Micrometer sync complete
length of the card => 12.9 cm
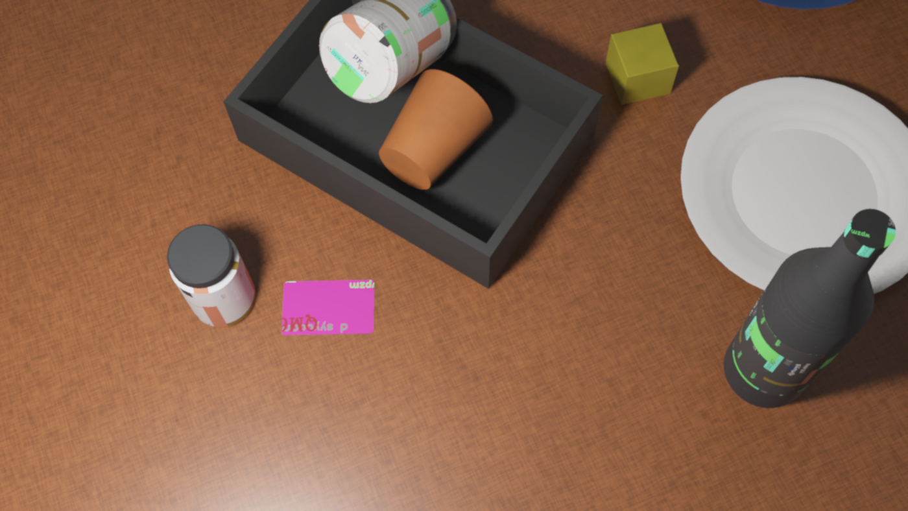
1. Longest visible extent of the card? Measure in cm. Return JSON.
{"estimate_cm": 12.9}
